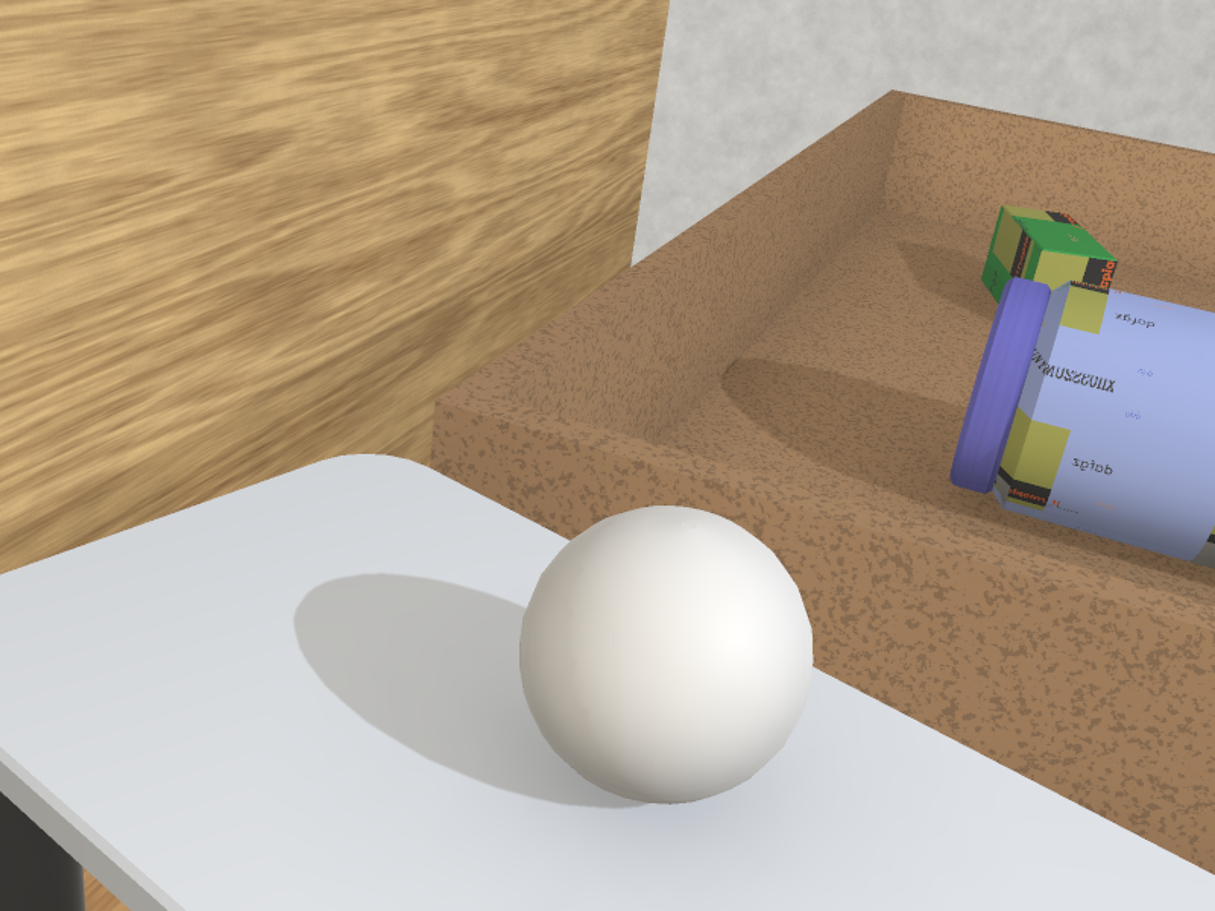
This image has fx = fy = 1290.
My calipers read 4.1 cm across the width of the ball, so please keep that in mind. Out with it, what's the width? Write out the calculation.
Physical span: about 4.1 cm (as stated)
There's nothing to calculate: the width is 4.1 cm.
